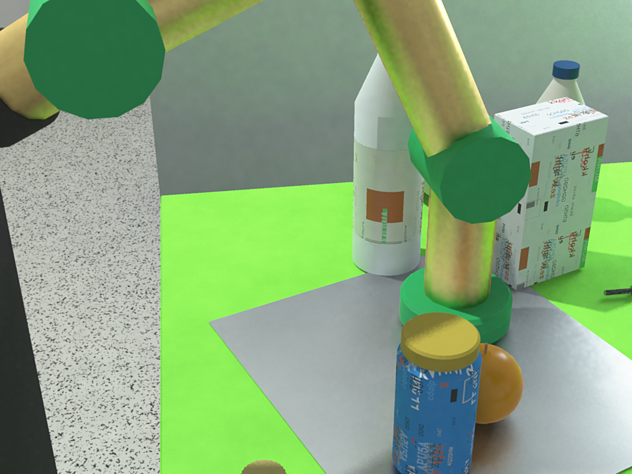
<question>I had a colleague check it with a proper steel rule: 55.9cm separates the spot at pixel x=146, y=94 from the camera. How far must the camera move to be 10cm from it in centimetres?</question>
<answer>45.9cm</answer>
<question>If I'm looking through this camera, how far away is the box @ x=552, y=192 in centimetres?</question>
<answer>Approx. 90cm</answer>
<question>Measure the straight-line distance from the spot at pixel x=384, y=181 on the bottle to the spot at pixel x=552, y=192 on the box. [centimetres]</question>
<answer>Approx. 16.4cm</answer>
